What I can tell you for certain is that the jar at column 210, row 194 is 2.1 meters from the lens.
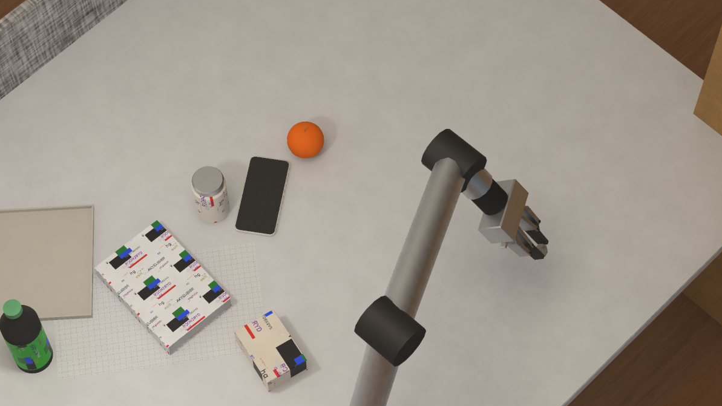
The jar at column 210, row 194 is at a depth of 2.1 meters.
